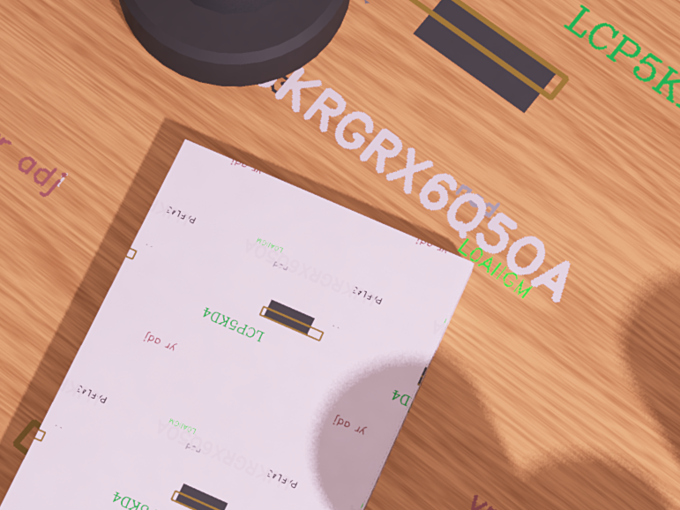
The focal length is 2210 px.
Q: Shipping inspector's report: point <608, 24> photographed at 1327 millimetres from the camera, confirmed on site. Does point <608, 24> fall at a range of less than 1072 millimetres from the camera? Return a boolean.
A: false
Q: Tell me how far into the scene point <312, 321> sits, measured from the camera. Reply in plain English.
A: The camera is 1244 millimetres from point <312, 321>.
